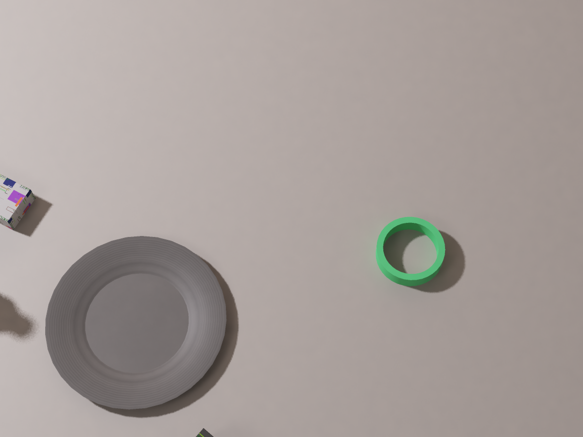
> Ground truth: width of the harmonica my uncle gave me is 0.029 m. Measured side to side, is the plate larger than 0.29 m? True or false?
false
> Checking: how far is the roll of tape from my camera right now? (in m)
1.47 m
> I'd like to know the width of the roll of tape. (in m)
0.09 m
